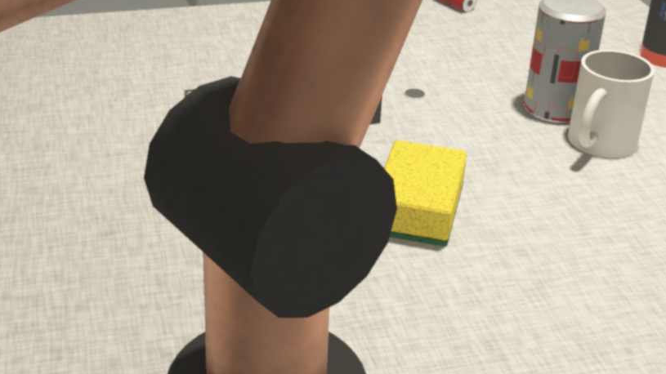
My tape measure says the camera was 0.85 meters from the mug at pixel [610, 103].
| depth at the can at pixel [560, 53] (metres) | 0.883 |
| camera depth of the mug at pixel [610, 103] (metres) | 0.85 |
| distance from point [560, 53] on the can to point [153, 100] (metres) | 0.364 |
